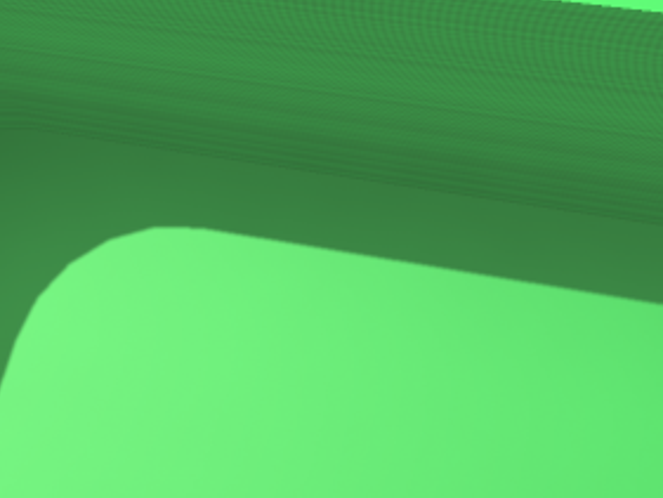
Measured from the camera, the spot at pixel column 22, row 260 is 0.3 meters away.
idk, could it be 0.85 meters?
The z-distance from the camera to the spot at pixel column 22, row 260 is 0.3 meters.
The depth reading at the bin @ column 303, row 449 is 0.27 meters.
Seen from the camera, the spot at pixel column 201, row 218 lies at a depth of 0.29 meters.
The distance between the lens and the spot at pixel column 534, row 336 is 0.27 meters.
